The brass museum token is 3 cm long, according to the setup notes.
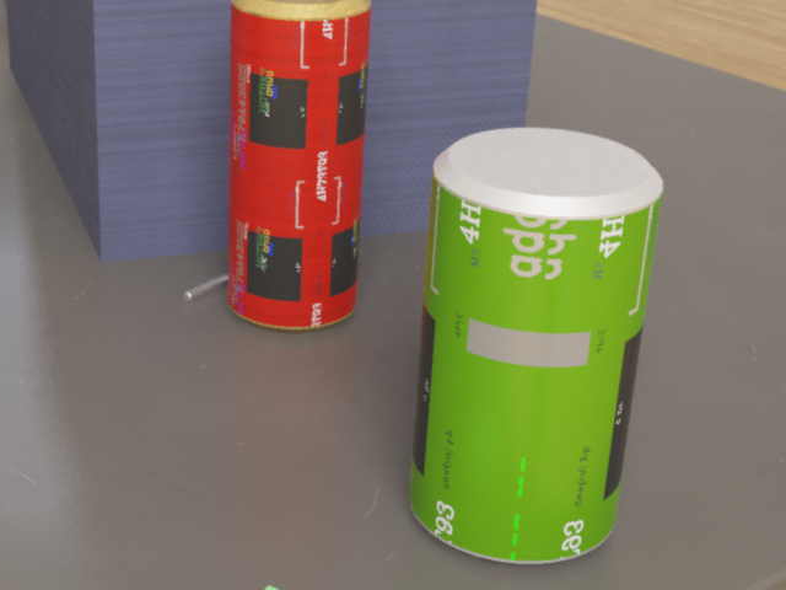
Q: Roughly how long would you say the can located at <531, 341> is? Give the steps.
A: Depth ~ 45.3 cm
Edge pixels: (493, 562), (554, 130)
Size in the image = sqrt((554 - 493)**2 + (562 - 130)**2) = 436 px
Focal length ~ 1490 px
Physical size = depth * size in the image / focal length = 45.3 * 436 / 1490 = 13.3 cm
